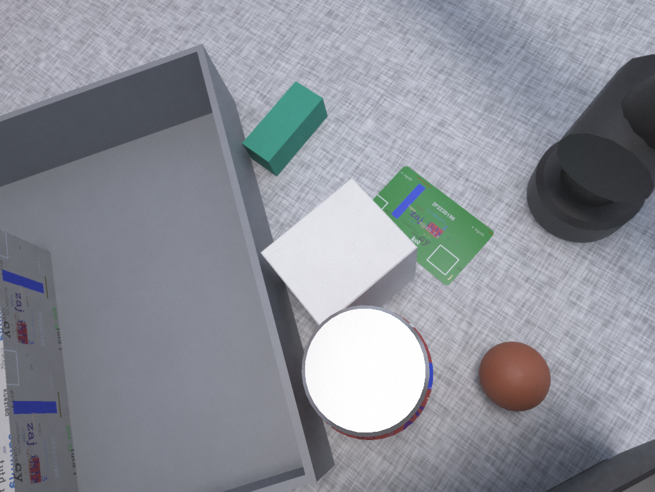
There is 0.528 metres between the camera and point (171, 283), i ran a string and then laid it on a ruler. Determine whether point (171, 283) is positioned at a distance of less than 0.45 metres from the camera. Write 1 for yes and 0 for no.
0
